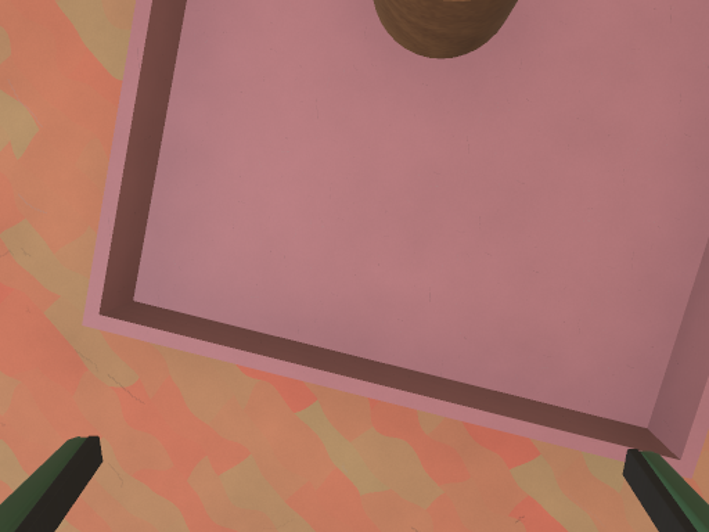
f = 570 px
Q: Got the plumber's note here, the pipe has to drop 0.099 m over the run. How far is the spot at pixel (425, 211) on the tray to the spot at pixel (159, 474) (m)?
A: About 0.173 m.
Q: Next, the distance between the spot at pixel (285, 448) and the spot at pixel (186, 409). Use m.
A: About 0.049 m.
